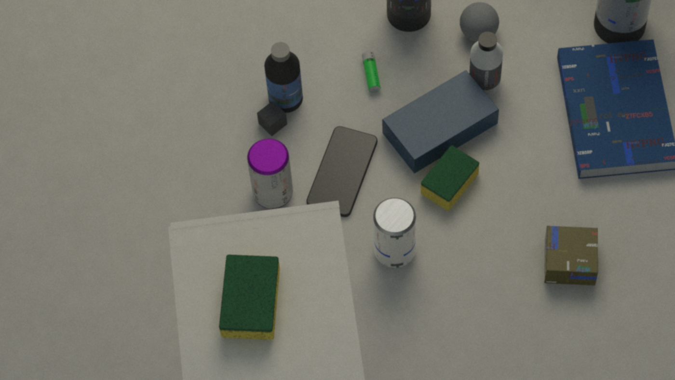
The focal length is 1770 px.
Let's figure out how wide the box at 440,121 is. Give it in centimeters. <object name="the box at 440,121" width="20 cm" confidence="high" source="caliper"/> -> 20 cm
